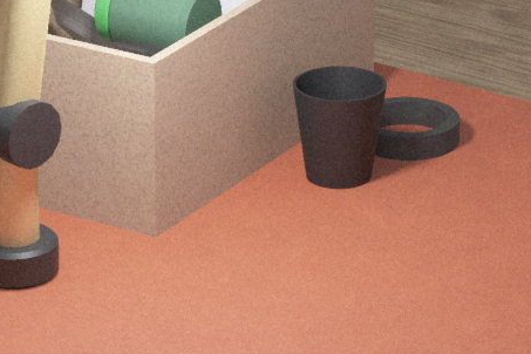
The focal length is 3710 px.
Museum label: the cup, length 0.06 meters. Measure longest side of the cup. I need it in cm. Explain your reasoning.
Real span = 6.0 cm (given)
No estimate is needed, so the answer is 6.0 cm.
